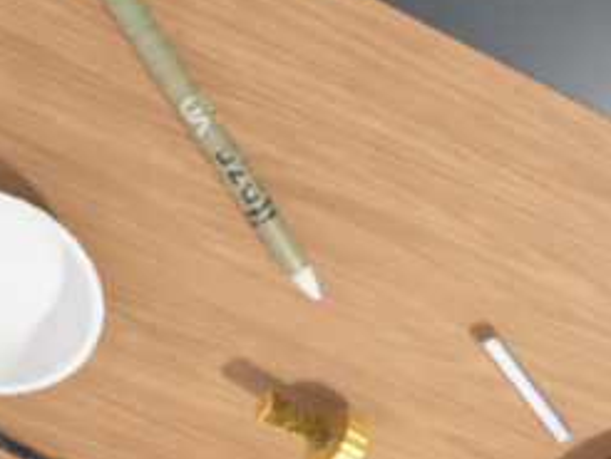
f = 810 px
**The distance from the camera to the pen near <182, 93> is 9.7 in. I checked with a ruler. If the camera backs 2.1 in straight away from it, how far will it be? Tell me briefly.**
That would be 11.8 in.

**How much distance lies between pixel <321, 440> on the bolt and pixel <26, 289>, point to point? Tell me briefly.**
I get 4.7 in.

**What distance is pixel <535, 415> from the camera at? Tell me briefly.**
12.3 in from the camera.

